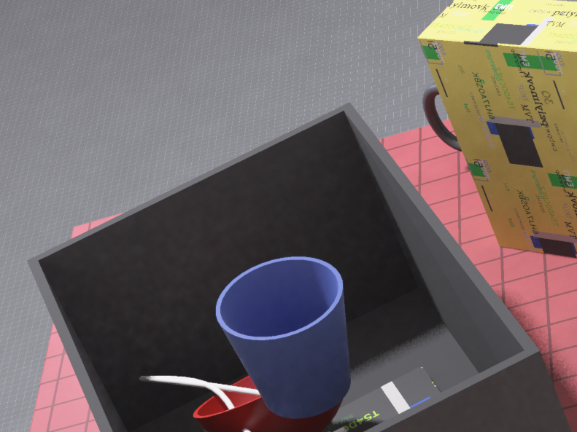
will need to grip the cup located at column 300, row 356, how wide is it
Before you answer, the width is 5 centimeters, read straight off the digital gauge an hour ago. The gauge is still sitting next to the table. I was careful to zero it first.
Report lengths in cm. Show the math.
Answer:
True size ≈ 5.0 cm (from the question)
Answer: 5.0 cm
